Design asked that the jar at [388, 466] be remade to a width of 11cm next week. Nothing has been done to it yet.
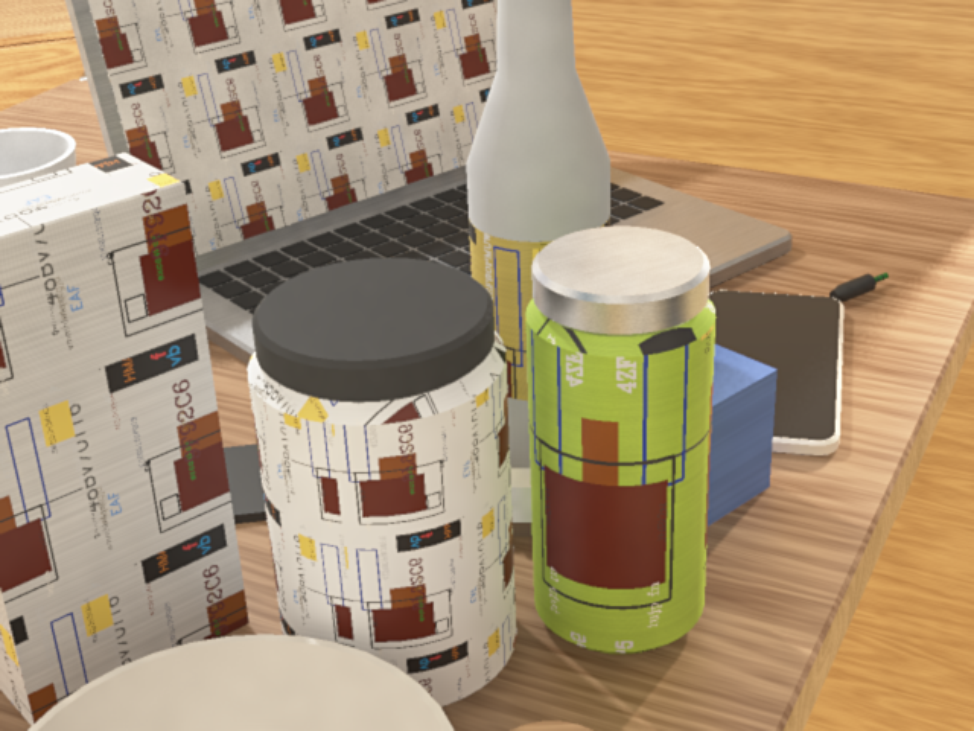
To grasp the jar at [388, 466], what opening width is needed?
Approx. 8.4cm

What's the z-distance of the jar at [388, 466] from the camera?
Approx. 46.4cm

